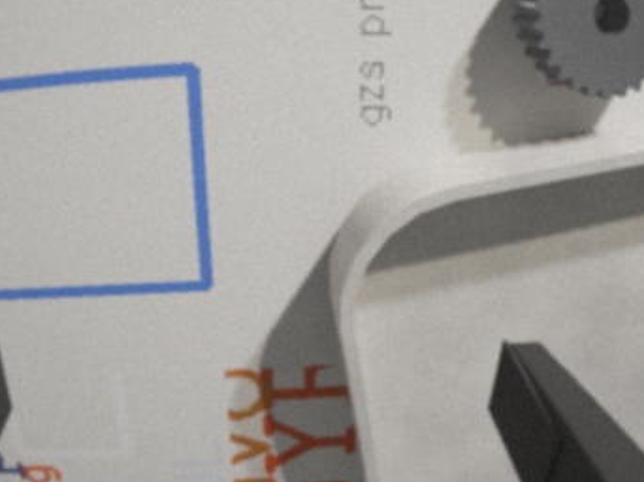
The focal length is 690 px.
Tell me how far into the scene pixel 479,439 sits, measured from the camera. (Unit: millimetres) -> Roughly 216 mm.
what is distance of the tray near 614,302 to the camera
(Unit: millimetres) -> It's roughly 201 mm from the lens.
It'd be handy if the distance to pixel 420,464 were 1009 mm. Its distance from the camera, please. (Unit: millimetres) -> About 217 mm.
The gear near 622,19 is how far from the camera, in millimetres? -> It's about 158 mm away.
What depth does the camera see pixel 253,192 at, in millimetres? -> Maybe 178 mm.
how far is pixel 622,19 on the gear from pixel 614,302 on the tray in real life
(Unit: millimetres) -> Somewhere around 87 mm.
